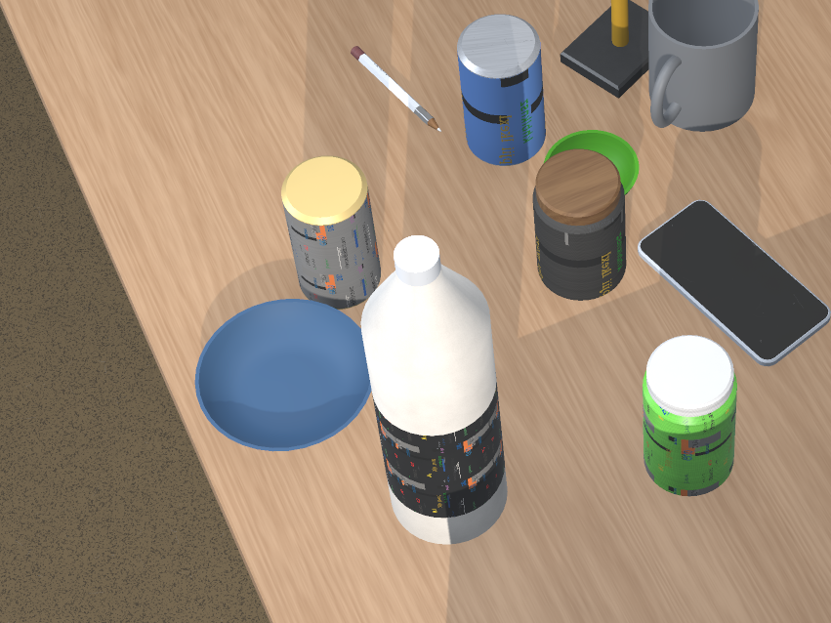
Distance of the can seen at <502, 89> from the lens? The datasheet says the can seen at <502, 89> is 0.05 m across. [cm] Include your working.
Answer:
Actual size = 5.0 cm (from the question)
Endpoints: (461, 92), (542, 87)
Size in pixels = sqrt((542 - 461)^2 + (92 - 87)^2) = 81 px
Focal length ≈ 2540 px
Depth = focal length * actual size / size in pixels = 2540 * 5.0 / 81 = 156.8 cm
